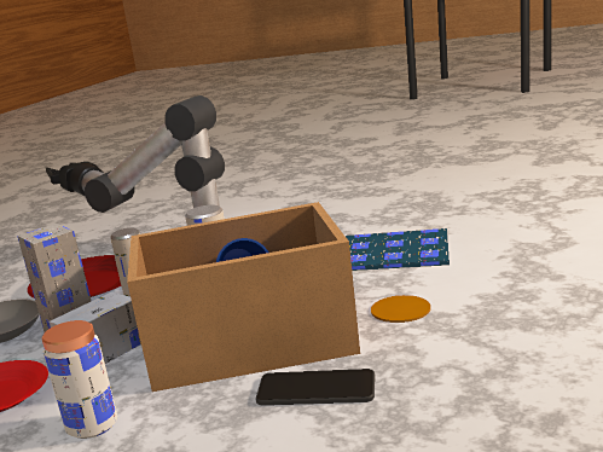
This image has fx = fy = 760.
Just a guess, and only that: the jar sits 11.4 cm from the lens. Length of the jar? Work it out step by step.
Distance ~ 97.0 cm
Endpoints: (65, 323), (93, 437)
Size in the image = sqrt((93 - 65)**2 + (437 - 323)**2) = 117 px
Real size = distance * size in the image / focal length = 97.0 * 117 / 760 = 14.9 cm
